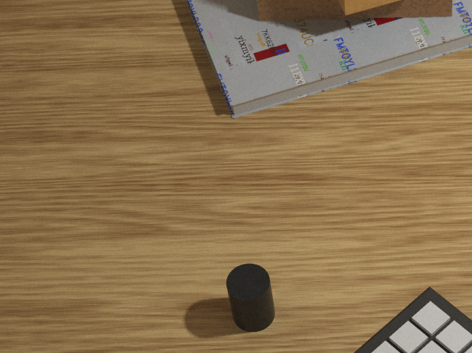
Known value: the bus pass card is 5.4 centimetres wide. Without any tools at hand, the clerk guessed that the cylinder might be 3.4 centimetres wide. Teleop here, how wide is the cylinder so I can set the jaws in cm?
2.5 centimetres
